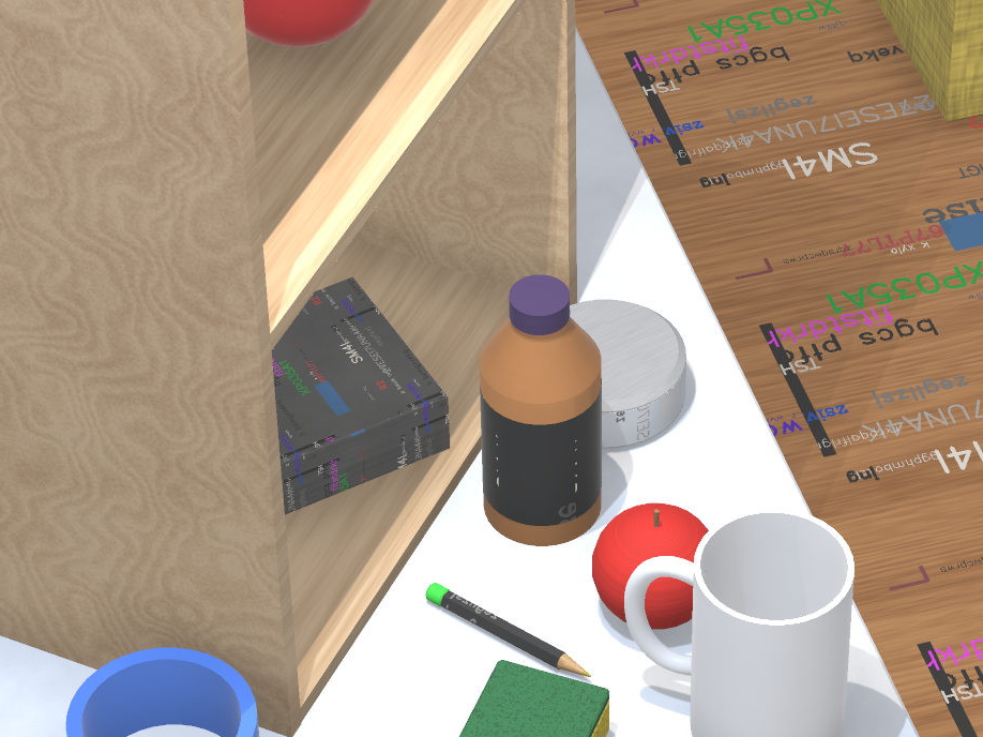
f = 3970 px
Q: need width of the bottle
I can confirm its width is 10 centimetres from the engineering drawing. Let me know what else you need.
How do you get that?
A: Actual span = 10.0 cm (your figure)
There's nothing to calculate: the width is 10.0 cm.
